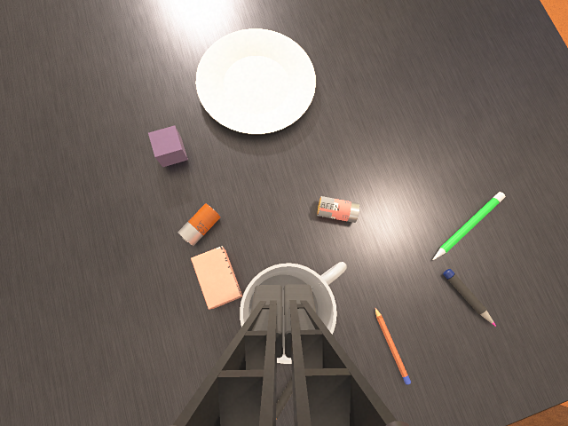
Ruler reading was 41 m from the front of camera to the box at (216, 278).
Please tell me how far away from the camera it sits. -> About 41 centimeters, going by the photo. Is 41 m a typo?
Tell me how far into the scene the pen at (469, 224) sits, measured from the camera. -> Estimated at 46.8 centimeters.
